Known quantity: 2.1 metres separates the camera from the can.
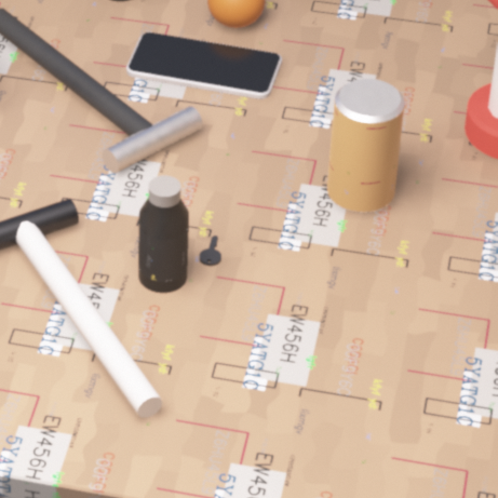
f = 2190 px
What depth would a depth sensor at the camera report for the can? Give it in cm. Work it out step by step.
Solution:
Distance from the camera ≈ 210.0 cm (your figure)
Answer: 210.0 cm
